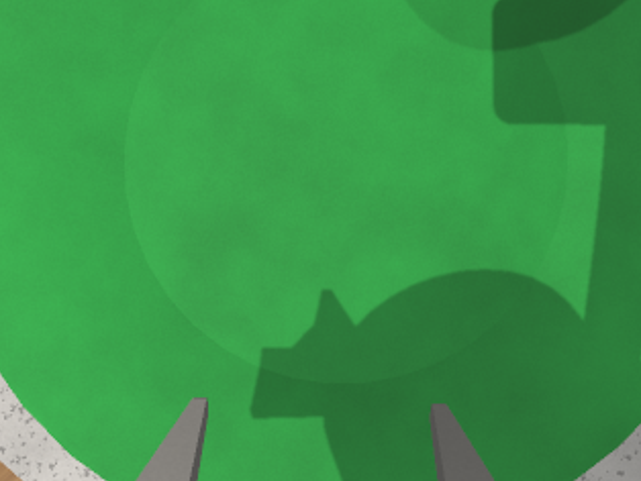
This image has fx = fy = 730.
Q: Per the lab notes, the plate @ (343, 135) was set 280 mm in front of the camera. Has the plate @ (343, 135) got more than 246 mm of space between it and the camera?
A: yes
